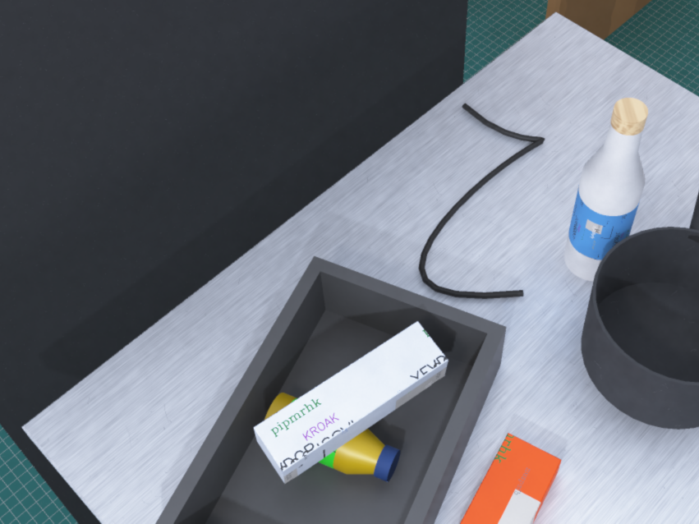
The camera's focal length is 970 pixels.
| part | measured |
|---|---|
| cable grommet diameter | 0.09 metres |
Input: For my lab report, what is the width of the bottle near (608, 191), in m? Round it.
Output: 0.06
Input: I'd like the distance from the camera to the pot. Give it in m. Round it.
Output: 0.99
